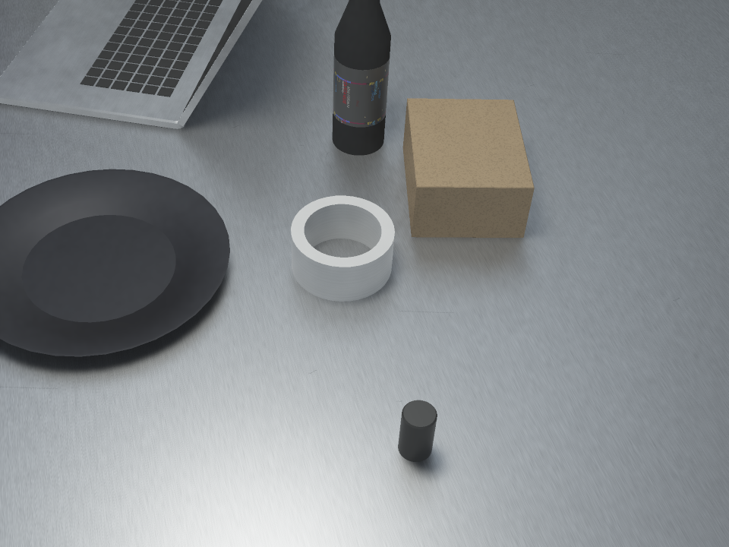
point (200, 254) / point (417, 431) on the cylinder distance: 31 cm
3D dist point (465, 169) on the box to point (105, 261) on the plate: 37.3 cm
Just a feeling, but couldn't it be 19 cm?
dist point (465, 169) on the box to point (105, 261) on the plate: 37.3 cm
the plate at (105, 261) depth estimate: 97.3 cm
